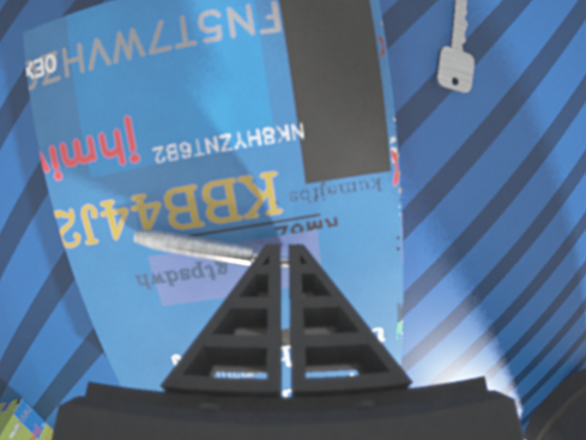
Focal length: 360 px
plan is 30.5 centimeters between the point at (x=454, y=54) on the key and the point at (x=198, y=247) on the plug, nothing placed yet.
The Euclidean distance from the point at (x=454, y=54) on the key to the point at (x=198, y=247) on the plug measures 13.1 centimeters.
